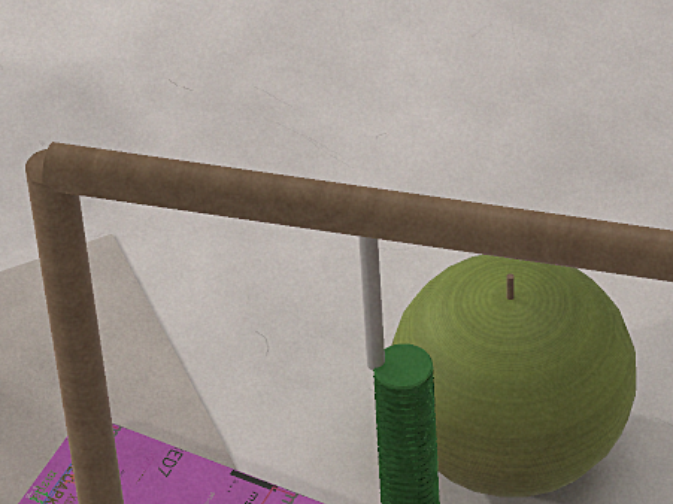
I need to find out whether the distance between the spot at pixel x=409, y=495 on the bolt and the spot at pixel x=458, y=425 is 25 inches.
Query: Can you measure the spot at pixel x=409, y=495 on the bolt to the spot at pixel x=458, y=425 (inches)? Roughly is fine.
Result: about 18 inches
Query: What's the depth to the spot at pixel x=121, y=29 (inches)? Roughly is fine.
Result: about 55 inches
